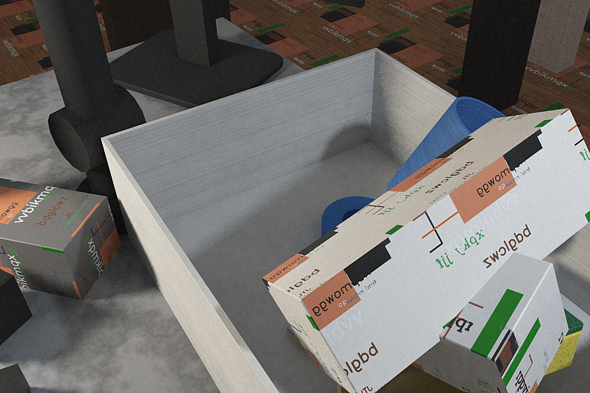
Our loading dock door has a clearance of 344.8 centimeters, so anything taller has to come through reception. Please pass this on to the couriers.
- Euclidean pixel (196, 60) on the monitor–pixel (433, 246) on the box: 60.8 centimeters.
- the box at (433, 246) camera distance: 34.9 centimeters.
